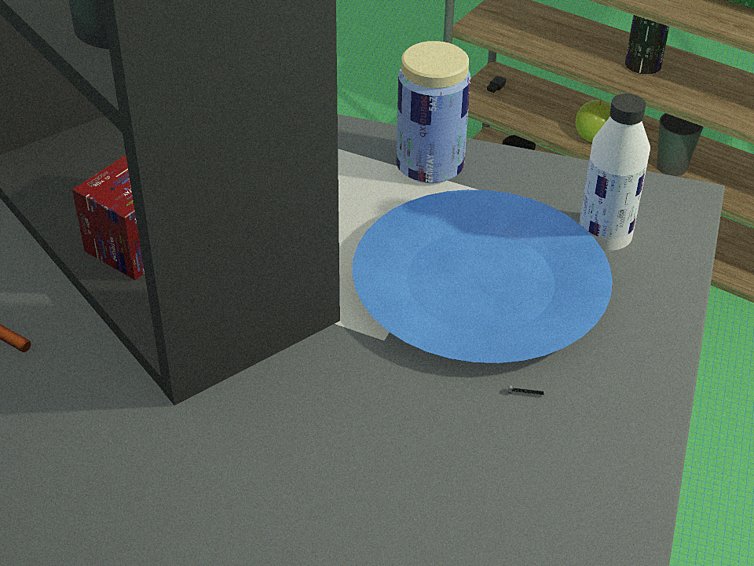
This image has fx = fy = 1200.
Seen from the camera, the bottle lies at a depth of 108.2 cm.
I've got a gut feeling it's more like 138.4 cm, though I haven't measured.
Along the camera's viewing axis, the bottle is 108.2 cm out.
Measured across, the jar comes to 6.8 cm.
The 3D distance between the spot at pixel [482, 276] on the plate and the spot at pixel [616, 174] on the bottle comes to 15.1 cm.
